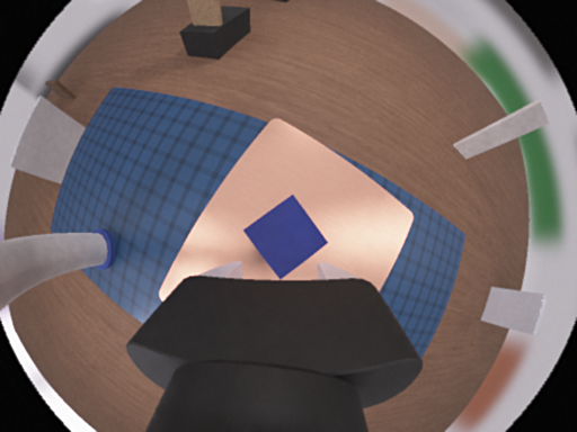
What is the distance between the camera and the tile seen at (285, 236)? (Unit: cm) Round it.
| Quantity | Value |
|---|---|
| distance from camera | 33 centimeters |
33 centimeters.
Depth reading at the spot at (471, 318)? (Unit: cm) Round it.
~109 centimeters.
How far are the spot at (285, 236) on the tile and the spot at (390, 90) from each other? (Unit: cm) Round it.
~163 centimeters.
